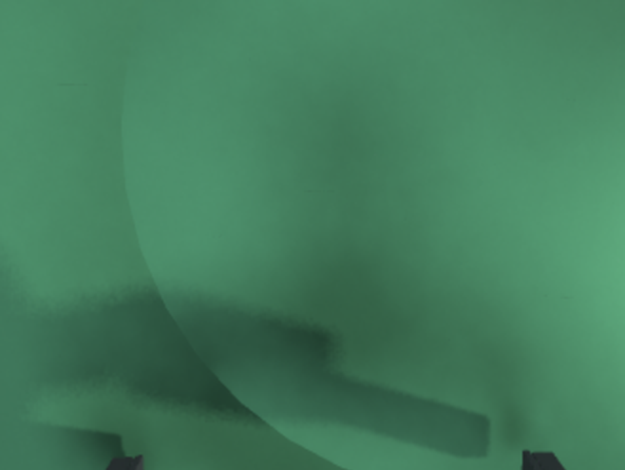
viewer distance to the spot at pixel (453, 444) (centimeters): 12
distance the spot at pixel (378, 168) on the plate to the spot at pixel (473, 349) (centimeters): 4
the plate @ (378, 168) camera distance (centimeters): 11
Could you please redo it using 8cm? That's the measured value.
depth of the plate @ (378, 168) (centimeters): 8
